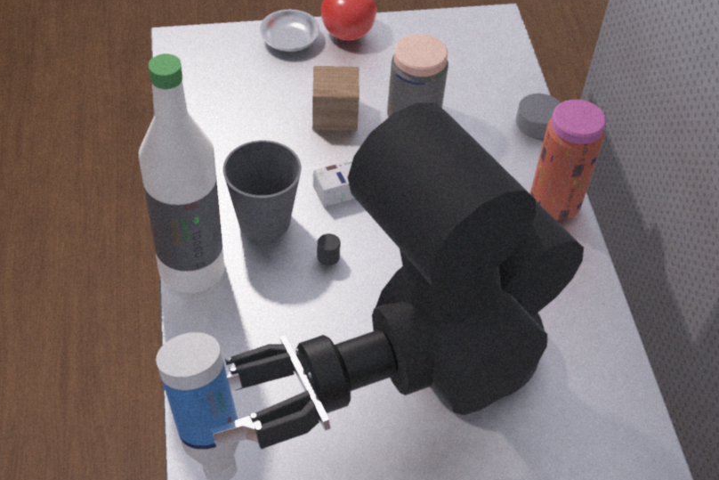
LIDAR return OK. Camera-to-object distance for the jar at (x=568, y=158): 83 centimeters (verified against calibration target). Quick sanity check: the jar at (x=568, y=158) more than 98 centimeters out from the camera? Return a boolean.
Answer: false
